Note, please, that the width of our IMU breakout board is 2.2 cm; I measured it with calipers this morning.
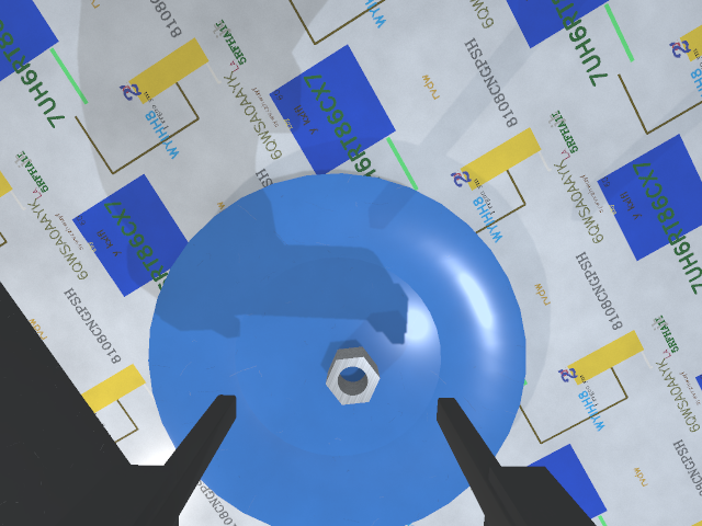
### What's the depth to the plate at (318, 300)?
18.6 cm

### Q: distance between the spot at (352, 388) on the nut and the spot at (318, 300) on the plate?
6.7 cm

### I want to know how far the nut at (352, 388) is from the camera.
18.2 cm

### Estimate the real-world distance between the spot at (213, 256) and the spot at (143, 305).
7.2 cm

